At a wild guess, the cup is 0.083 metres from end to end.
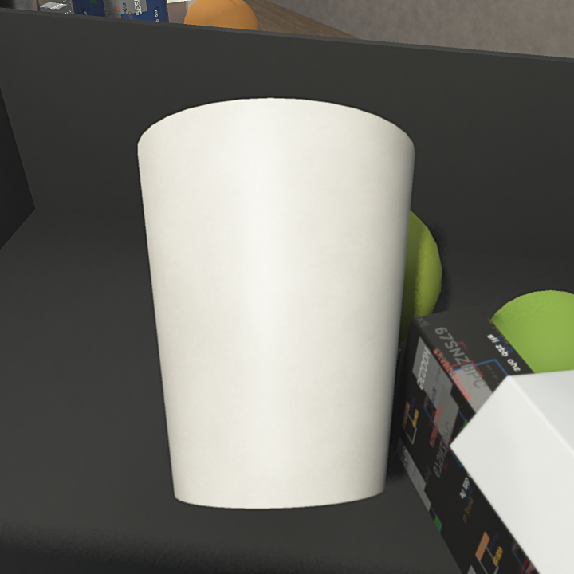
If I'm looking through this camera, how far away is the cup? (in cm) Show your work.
Real span ≈ 10.6 cm
Opposite edges: (276, 99), (276, 507)
Span in the image = 507 − 99 = 408 px
Focal length ≈ 620 px
Distance from the camera = focal length × real span / span in the image = 620 × 10.6 / 408 = 16.1 cm
